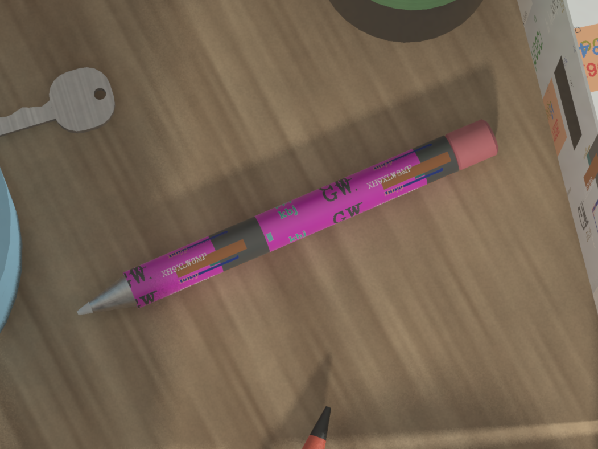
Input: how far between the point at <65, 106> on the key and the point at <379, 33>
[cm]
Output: Approximately 10.6 cm
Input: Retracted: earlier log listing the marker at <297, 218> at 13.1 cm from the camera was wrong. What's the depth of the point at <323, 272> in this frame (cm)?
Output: Approximately 94.3 cm
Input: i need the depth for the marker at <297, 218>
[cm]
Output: Approximately 93.4 cm
